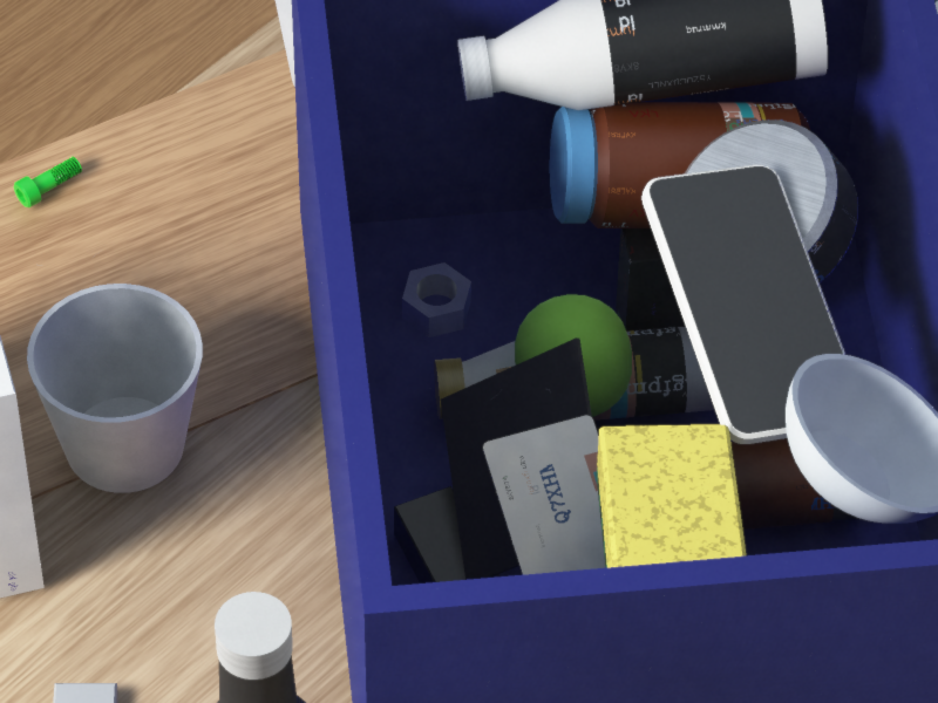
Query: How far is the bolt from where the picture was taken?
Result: ~1.98 meters
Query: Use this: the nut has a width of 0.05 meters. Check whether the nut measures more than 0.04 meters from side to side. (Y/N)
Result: Y
